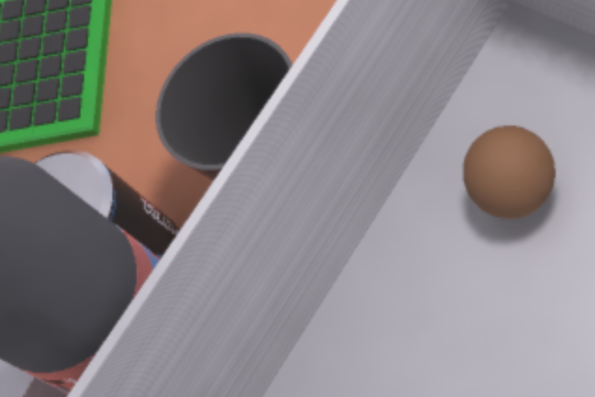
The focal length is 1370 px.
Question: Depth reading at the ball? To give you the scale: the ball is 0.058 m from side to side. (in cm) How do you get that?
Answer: True size ≈ 5.8 cm (your figure)
Edges: (463, 172), (554, 172)
Size in pixels = 554 - 463 = 91 px
Distance from the camera = focal length · true size / size in pixels = 1370 · 5.8 / 91 = 87.3 cm
